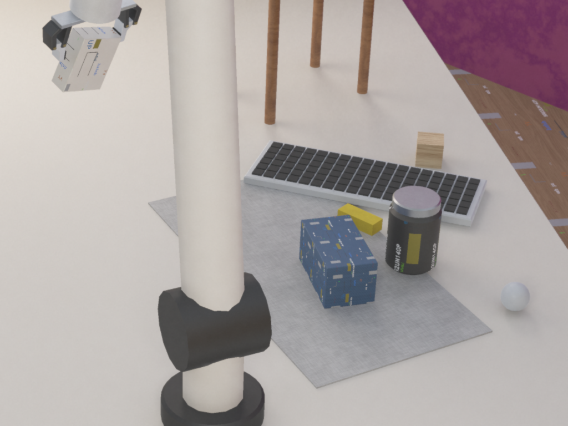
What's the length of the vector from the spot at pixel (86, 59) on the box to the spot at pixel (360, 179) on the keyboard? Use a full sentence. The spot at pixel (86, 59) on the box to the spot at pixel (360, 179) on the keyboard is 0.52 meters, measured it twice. Taking depth into account, the spot at pixel (86, 59) on the box and the spot at pixel (360, 179) on the keyboard are 0.52 meters apart.
